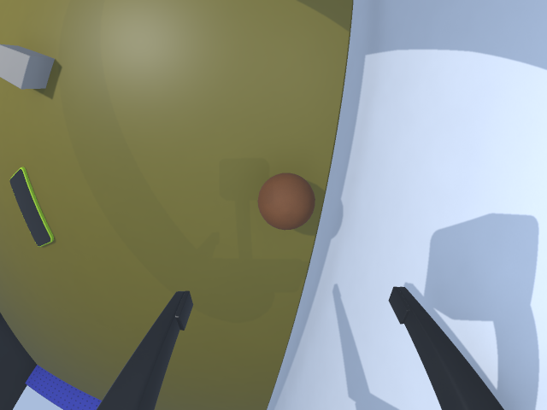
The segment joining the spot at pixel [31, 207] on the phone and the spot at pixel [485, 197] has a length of 542 mm.
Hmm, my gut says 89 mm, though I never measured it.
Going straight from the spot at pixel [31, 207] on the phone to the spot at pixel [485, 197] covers 542 mm.
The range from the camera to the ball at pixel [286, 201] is 211 mm.
